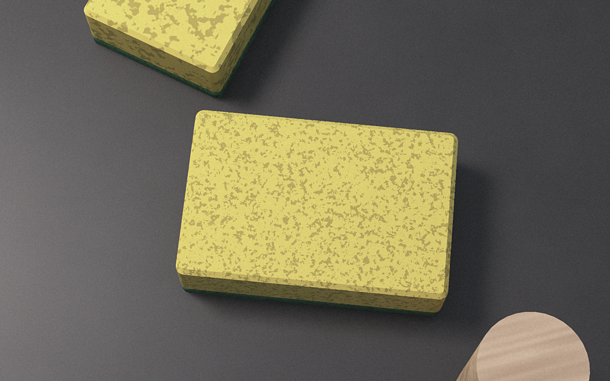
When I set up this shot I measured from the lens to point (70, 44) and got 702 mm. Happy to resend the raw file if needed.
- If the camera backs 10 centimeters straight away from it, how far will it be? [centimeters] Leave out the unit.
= 80.2
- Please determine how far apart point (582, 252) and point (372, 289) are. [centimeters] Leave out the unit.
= 11.9
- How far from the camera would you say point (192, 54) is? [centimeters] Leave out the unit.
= 66
